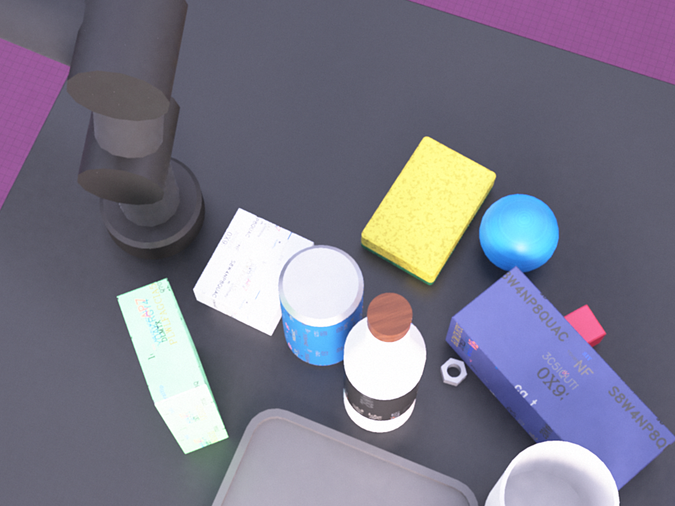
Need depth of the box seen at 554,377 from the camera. About 96 centimeters.
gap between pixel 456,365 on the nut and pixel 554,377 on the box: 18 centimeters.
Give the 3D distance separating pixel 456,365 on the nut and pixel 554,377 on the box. 18 centimeters.
